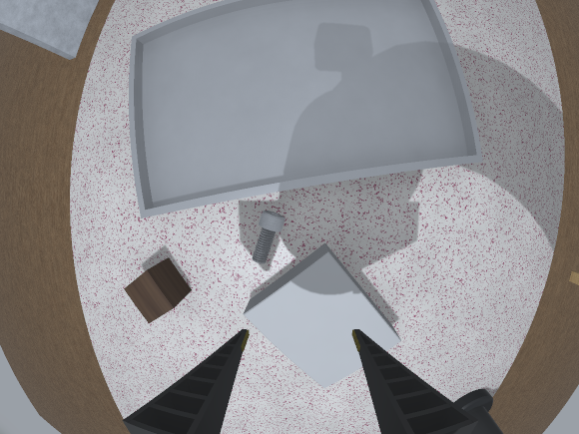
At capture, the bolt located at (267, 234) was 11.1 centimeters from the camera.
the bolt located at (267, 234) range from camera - 11.1 centimeters.
